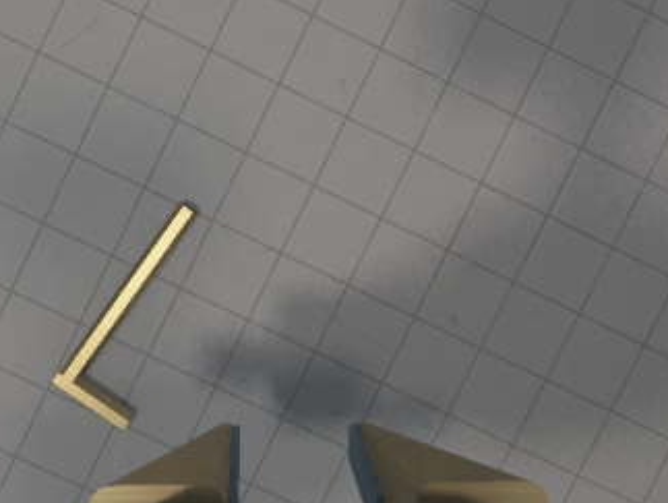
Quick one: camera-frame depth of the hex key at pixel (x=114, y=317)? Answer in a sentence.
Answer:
The hex key at pixel (x=114, y=317) sits 16.9 cm from the camera.
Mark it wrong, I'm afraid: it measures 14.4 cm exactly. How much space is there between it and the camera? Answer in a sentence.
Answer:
The camera sees the hex key at pixel (x=114, y=317) at a depth of 14.4 cm.
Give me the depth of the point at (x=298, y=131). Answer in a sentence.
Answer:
The camera is separated from the point at (x=298, y=131) by 14.6 cm.
